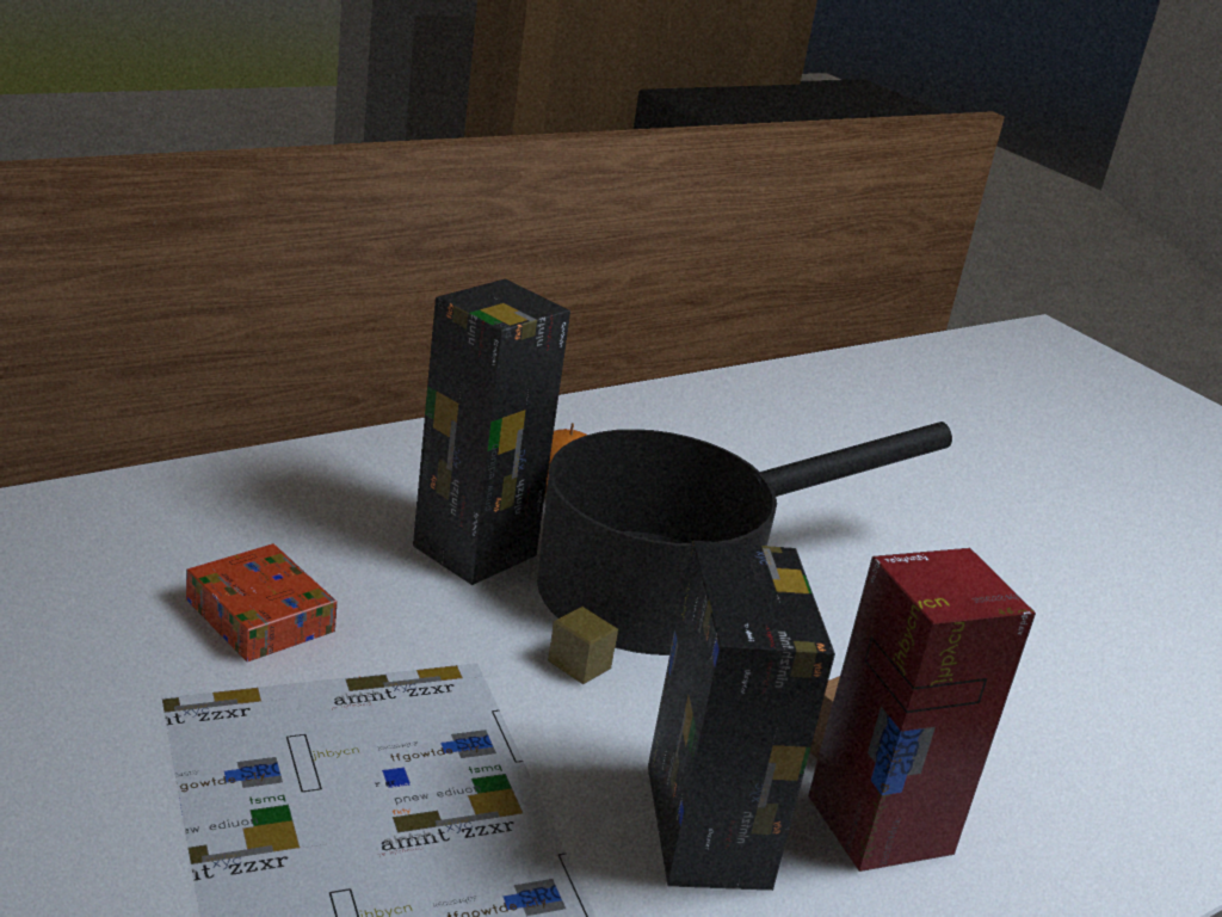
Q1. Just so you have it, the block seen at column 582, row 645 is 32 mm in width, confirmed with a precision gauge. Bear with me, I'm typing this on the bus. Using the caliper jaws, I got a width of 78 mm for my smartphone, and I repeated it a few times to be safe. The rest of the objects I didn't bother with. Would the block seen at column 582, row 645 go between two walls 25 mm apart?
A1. No.

